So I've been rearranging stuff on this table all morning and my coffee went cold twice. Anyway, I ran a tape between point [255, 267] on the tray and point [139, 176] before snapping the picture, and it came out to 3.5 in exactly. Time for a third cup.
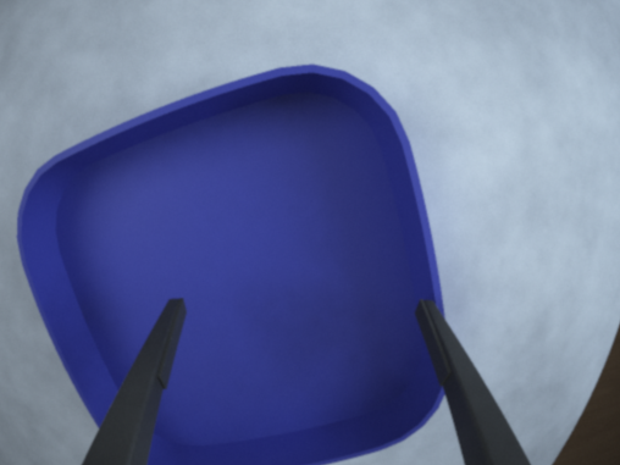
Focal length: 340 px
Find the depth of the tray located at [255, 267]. 7.6 in
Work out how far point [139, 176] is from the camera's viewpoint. 7.1 in
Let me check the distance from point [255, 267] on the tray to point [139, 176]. 3.5 in
